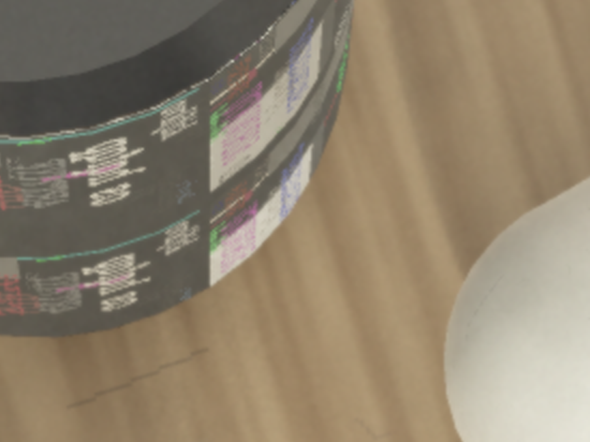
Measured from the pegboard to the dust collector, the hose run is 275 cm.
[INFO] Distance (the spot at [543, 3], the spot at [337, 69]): 5 cm
